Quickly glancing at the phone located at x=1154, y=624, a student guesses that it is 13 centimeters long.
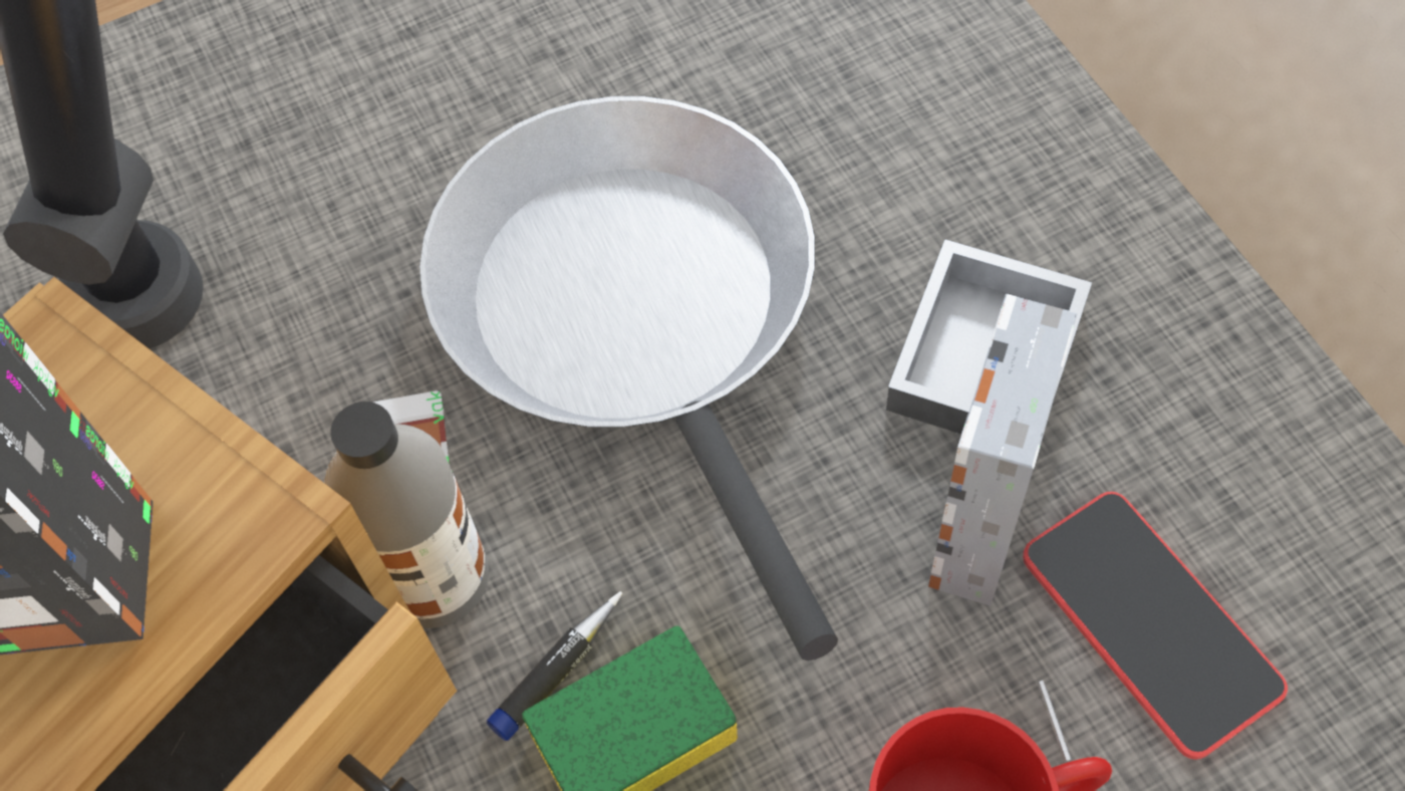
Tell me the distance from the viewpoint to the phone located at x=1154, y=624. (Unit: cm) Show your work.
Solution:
Real span ≈ 14.7 cm
Edge pixels: (1067, 516), (1243, 728)
Span in pixels = √((1243 − 1067)² + (728 − 516)²) = 276 px
Focal length ≈ 1610 px
Depth = focal length × real span / span in pixels = 1610 × 14.7 / 276 = 85.8 cm
